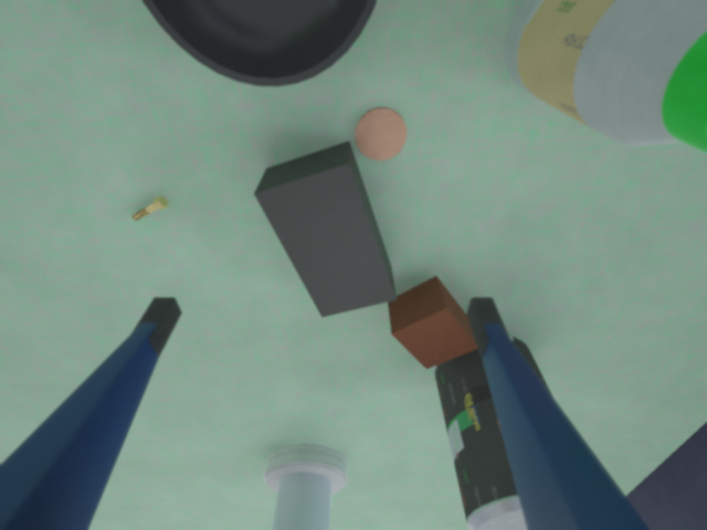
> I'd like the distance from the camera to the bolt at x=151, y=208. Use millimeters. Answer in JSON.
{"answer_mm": 187}
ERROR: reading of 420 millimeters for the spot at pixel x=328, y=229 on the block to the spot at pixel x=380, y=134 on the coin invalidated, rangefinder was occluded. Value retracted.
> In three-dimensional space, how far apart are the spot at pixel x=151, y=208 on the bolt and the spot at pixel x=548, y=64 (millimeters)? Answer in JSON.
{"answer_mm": 190}
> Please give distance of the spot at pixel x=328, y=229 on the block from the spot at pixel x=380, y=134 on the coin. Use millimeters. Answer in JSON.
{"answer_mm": 52}
